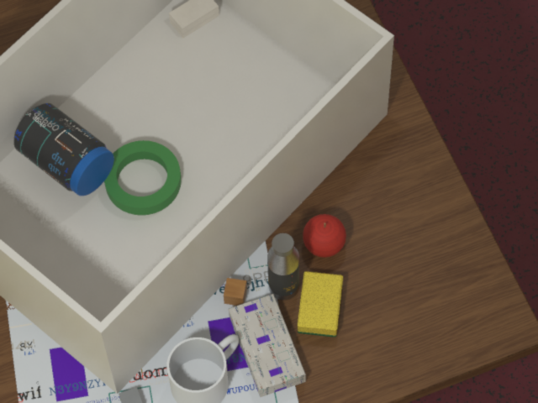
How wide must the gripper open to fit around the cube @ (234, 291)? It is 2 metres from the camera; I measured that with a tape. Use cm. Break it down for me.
Depth = 200.0 cm (as stated)
Endpoints: (225, 290), (245, 294)
Size in the image = sqrt((245 - 225)^2 + (294 - 290)^2) = 20 px
Focal length ≈ 1700 px
Real size = depth * size in the image / focal length = 200.0 * 20 / 1700 = 2.4 cm
